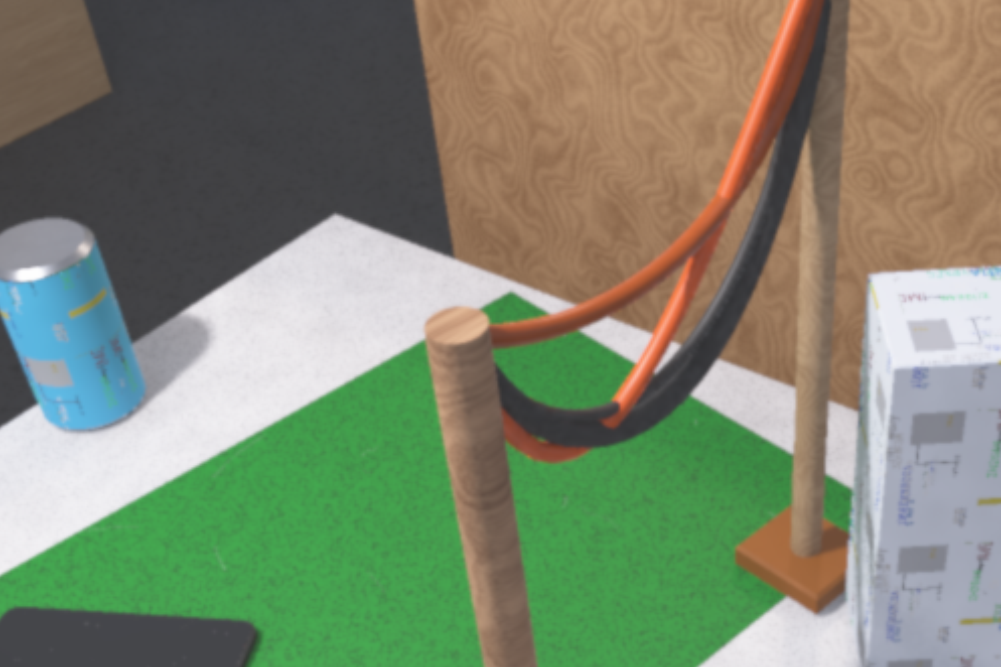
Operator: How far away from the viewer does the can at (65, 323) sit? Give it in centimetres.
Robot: 85.8
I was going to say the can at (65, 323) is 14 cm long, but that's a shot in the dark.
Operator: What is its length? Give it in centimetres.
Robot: 13.2
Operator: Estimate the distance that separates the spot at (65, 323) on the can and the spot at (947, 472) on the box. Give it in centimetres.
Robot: 54.2
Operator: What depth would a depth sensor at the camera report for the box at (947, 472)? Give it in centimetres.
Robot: 62.3
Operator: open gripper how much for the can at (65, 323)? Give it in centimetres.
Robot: 6.4
